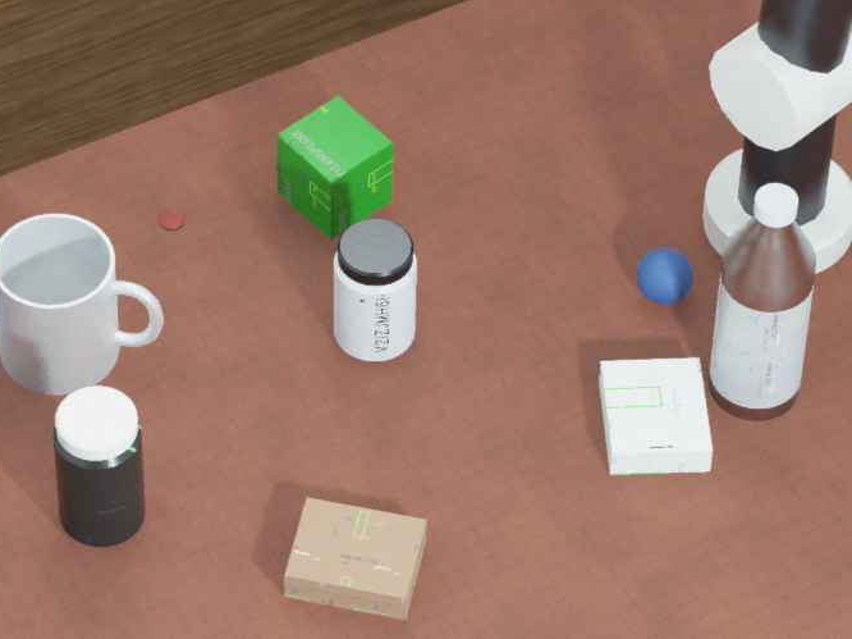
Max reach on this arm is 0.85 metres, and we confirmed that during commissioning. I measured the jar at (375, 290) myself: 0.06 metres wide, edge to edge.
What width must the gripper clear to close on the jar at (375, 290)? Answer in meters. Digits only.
0.06
